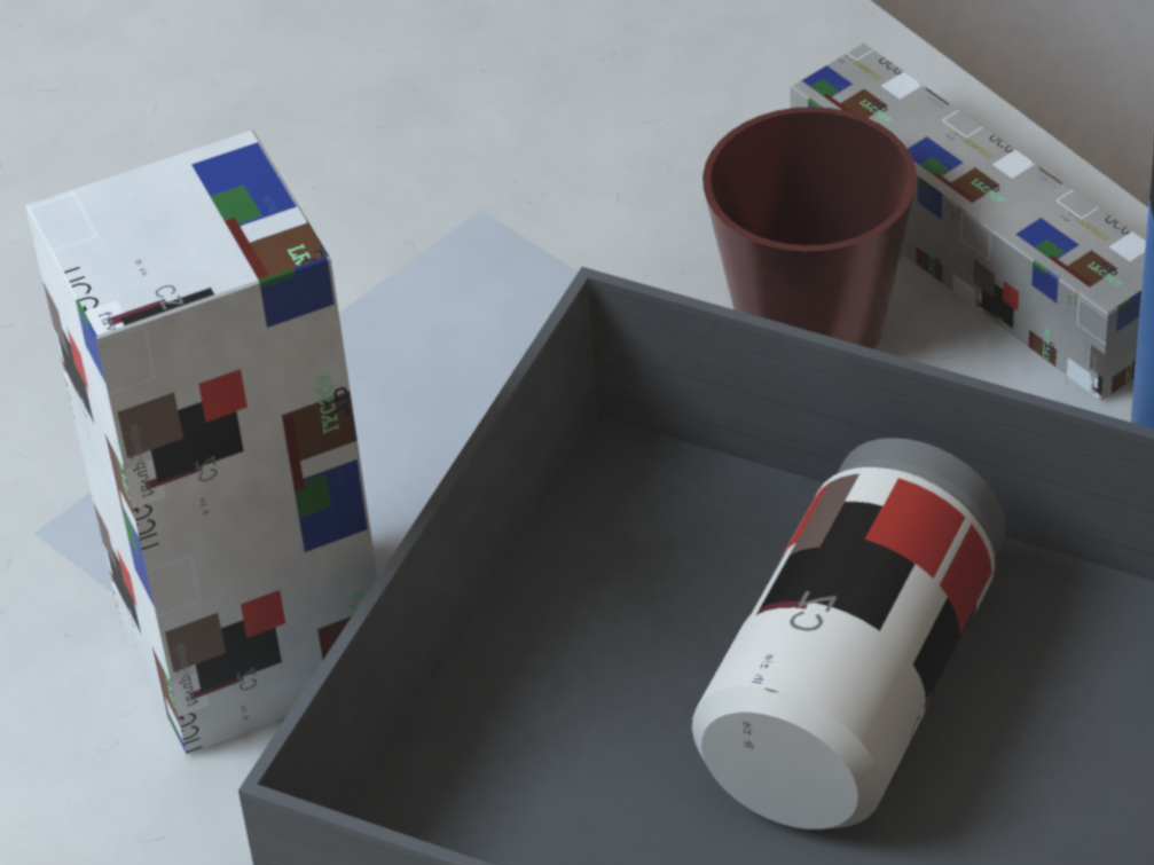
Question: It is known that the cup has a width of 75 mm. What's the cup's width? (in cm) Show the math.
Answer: True size ≈ 7.5 cm (your figure)
Answer: 7.5 cm
